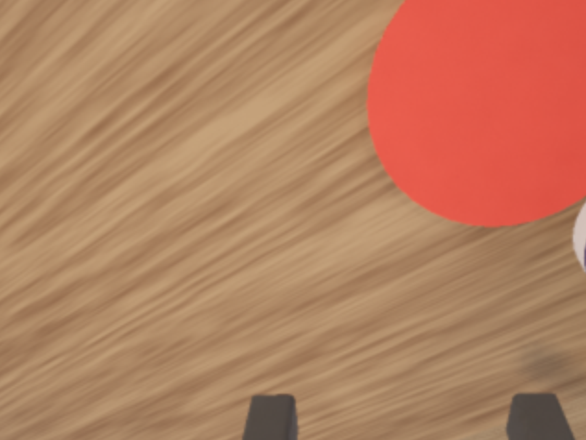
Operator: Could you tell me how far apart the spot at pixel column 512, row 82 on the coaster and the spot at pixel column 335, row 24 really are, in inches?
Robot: Somewhere around 2.6in.
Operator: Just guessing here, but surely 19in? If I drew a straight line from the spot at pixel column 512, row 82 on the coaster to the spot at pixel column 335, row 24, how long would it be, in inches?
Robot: approx 2.6in
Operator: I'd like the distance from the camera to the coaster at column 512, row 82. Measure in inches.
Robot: Depth: 7.1in.
